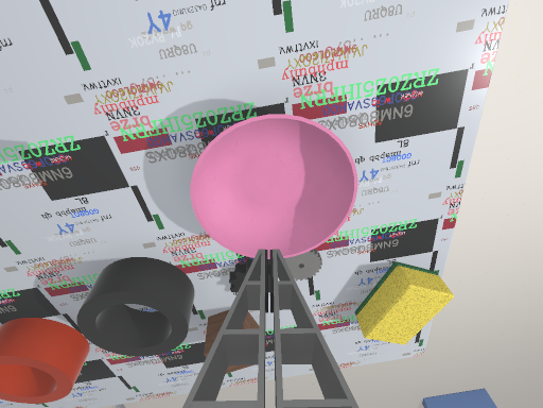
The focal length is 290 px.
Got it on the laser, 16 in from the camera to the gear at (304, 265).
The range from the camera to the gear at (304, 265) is 16 in.
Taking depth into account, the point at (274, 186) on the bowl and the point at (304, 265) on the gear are 5.2 in apart.
